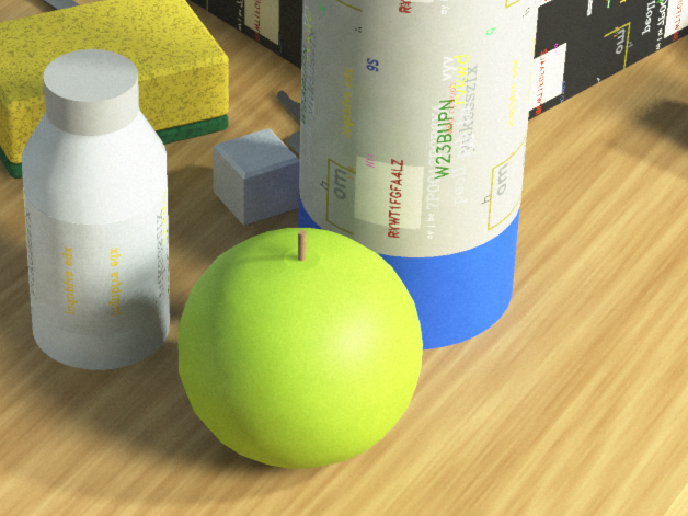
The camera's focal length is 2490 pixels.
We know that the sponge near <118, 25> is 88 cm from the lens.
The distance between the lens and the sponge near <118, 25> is 88 cm.
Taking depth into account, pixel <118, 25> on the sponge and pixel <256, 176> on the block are 9 cm apart.
